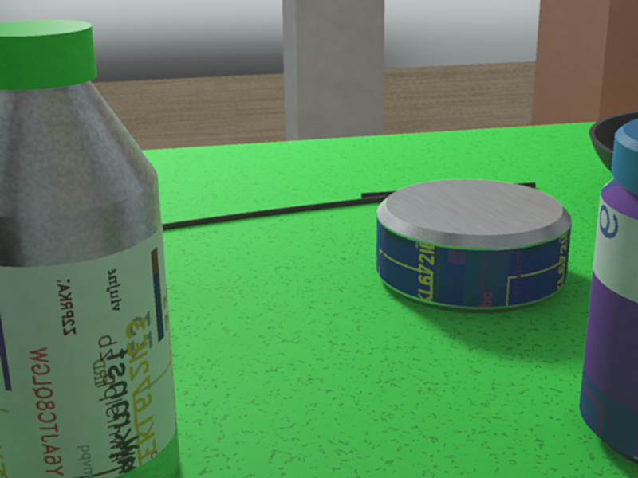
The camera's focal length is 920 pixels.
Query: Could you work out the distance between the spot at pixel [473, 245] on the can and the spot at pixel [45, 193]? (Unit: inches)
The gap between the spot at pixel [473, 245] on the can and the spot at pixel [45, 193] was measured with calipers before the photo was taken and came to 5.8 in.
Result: 5.8 in
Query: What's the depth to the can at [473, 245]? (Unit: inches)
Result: Around 11 in
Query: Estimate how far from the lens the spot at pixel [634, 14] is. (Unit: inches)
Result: Around 50.6 in
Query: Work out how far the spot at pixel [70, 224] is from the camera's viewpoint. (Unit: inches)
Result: Around 6.7 in
